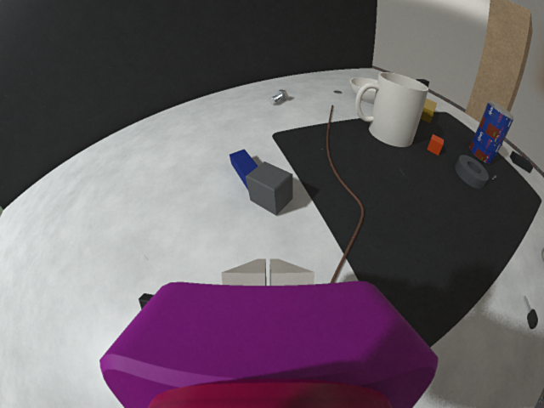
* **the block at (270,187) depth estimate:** 0.22 meters.
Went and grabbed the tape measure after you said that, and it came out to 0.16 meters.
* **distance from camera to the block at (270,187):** 0.16 meters.
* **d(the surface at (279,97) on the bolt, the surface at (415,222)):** 0.28 meters.
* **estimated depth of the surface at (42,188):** 0.26 meters.
